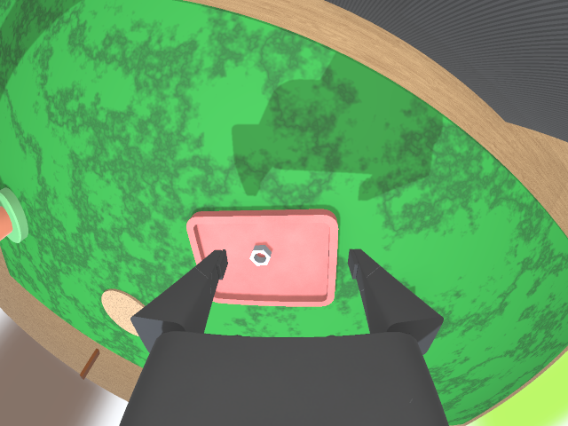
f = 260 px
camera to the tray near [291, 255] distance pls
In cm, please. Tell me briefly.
In camera coordinates, the tray near [291, 255] has a depth of 23 cm.
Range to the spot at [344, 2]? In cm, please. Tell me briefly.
The spot at [344, 2] has a depth from the camera of 66 cm.
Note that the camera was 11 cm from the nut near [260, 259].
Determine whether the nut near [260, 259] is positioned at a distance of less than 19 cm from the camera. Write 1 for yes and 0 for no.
1
